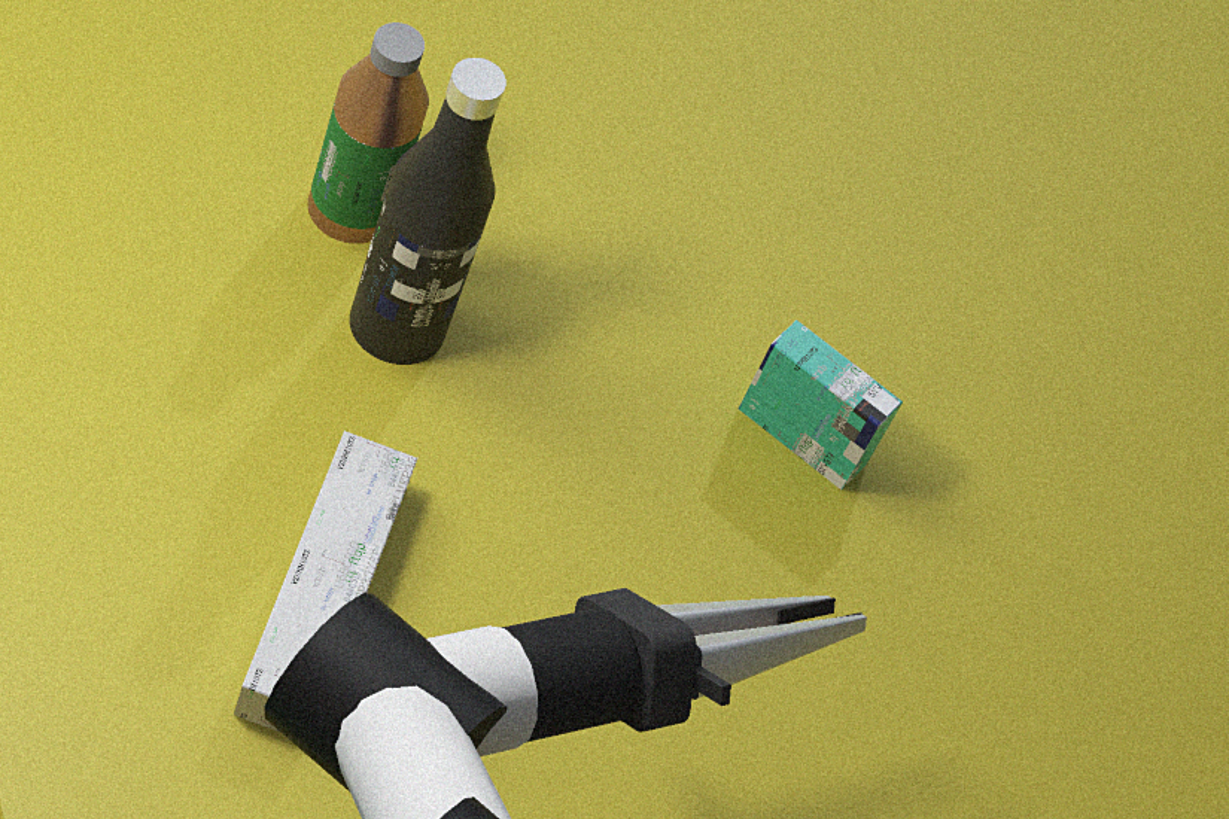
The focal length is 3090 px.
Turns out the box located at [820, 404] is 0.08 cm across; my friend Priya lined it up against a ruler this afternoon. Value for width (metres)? 0.08 cm can't be right. It looks like about 0.08 meters.
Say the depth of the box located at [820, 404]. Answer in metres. The box located at [820, 404] sits about 1.83 meters away.
